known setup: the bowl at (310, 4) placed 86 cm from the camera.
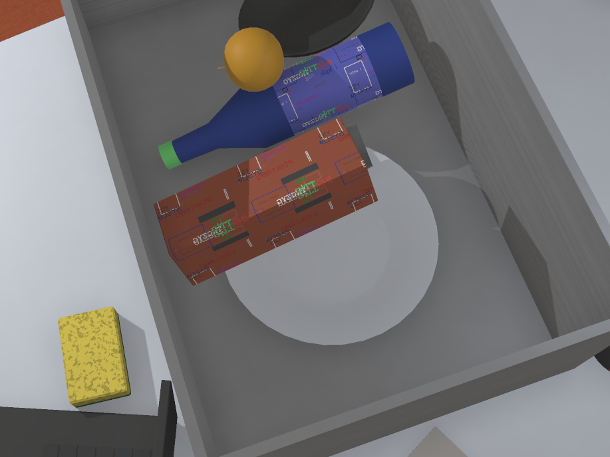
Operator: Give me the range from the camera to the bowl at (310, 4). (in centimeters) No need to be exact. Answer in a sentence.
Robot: That's given as 86 cm.
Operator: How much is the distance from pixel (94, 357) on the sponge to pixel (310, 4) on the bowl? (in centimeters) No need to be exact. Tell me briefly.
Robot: 41 cm
